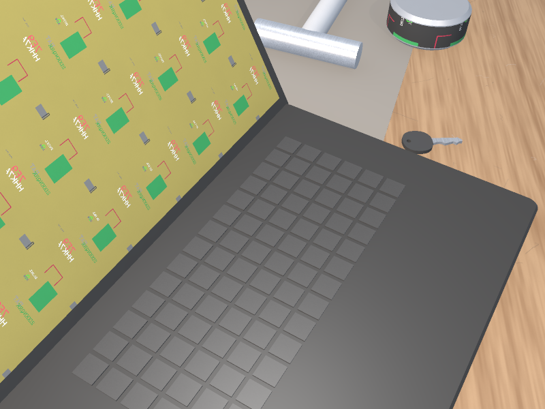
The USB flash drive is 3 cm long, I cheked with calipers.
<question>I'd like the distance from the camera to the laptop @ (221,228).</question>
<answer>48 cm</answer>
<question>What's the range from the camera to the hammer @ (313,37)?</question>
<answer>64 cm</answer>
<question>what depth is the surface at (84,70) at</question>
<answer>42 cm</answer>
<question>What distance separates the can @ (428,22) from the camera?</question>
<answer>65 cm</answer>
